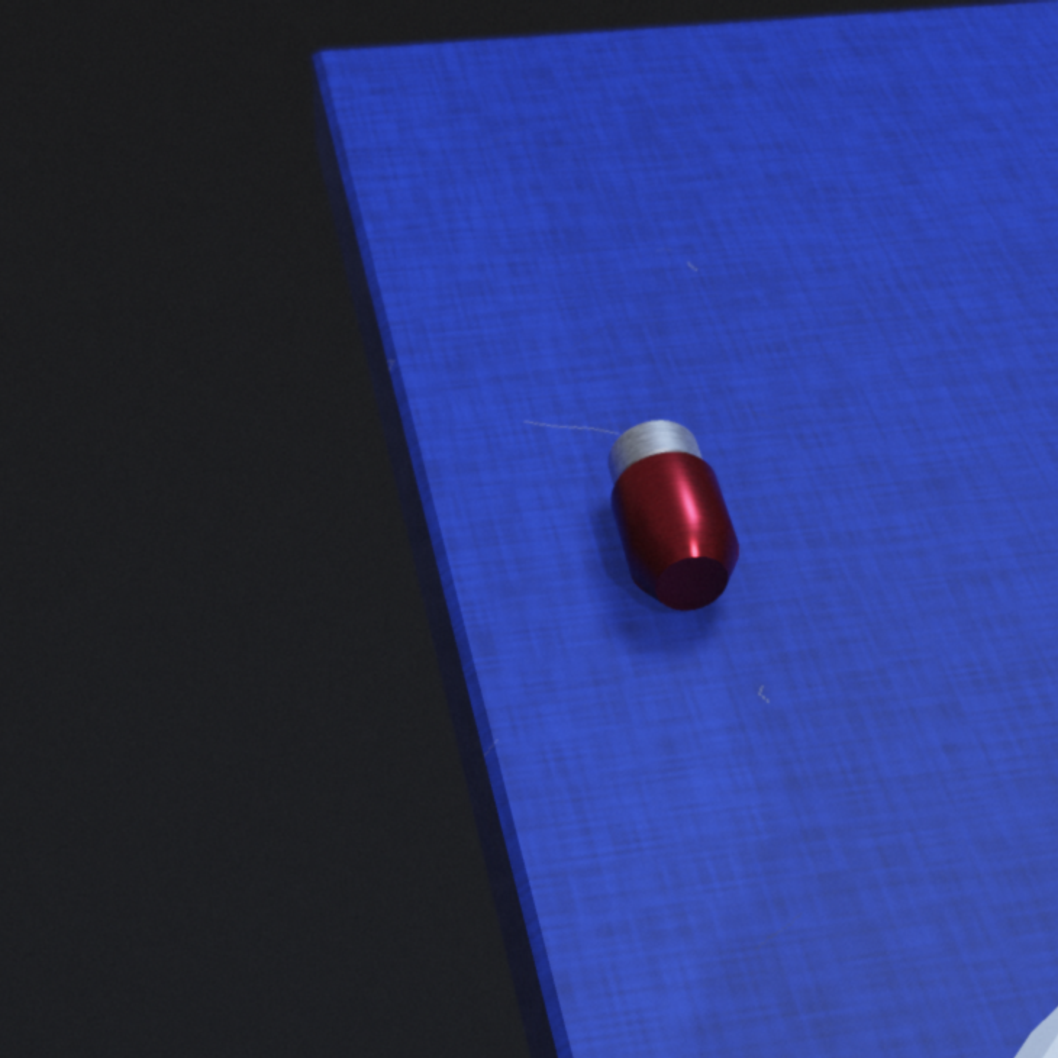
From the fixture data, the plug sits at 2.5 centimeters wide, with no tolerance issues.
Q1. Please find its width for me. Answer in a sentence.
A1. The width across the plug works out to 2.5 centimeters.

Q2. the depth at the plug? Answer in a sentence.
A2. The range from the camera to the plug is 52.3 centimeters.

